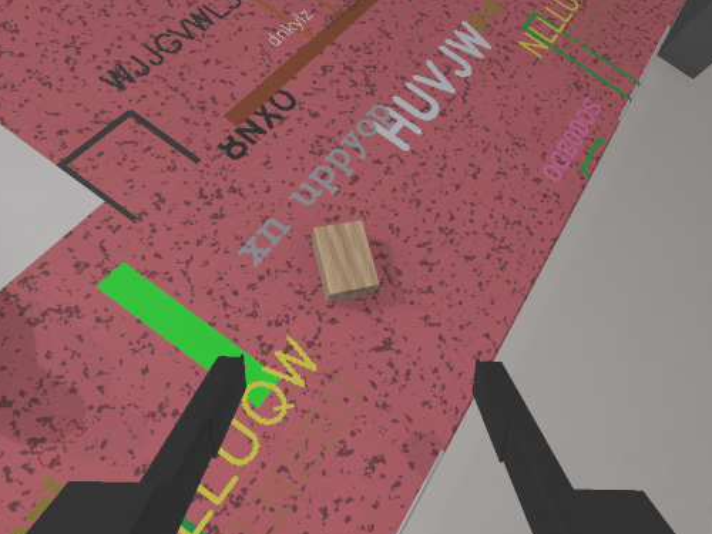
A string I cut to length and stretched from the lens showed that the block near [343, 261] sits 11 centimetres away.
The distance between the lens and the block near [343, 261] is 11 centimetres.
